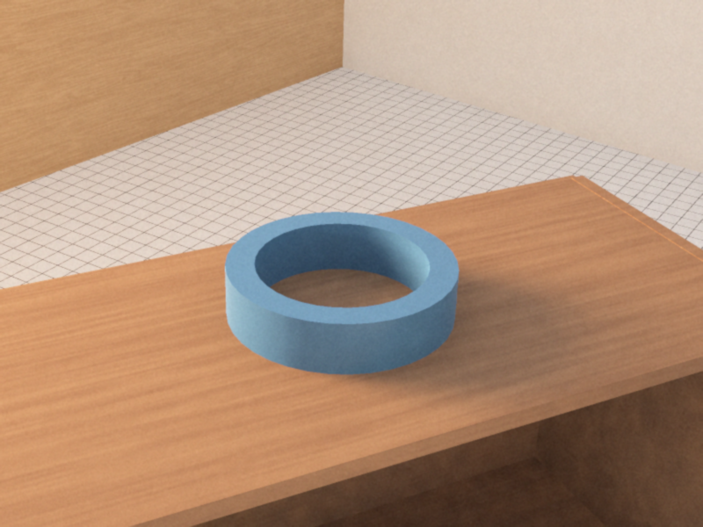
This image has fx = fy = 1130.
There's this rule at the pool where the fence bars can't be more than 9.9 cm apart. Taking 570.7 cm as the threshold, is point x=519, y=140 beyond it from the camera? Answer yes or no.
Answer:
no
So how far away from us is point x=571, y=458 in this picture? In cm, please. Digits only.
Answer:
69.1
